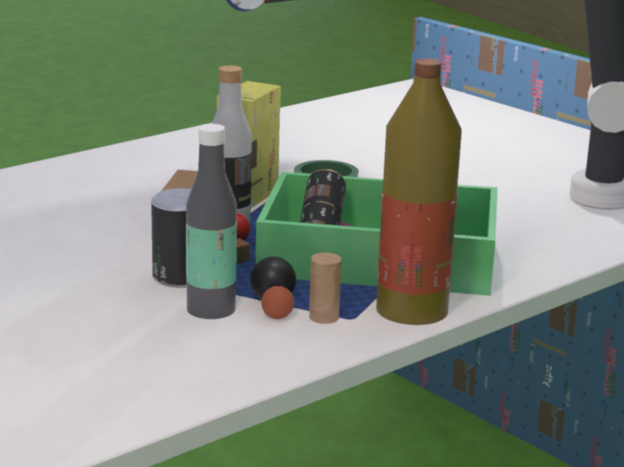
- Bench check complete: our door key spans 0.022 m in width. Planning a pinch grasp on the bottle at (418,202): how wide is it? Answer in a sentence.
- Edge to edge, the bottle at (418,202) spans 0.09 m.
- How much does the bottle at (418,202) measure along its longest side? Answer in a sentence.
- The span of the bottle at (418,202) along its longest direction is 0.32 m.
